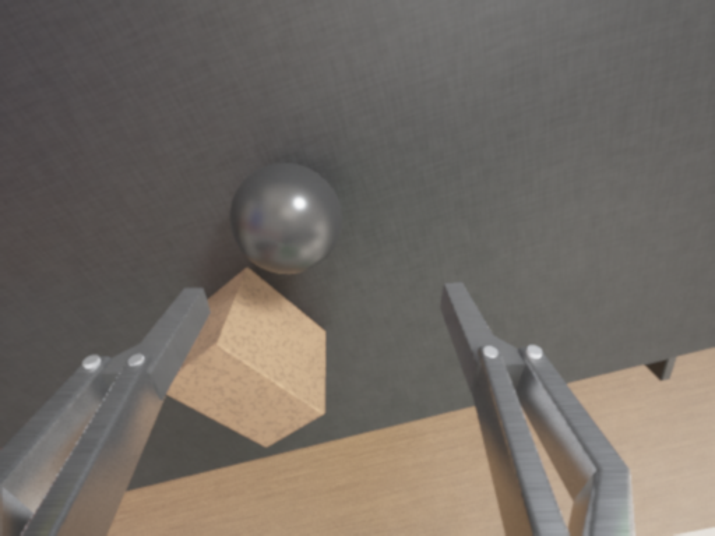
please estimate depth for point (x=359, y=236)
About 215 mm.
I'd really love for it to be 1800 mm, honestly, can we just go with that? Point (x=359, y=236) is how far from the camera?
About 215 mm.
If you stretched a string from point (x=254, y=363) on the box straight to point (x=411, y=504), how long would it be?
About 2795 mm.
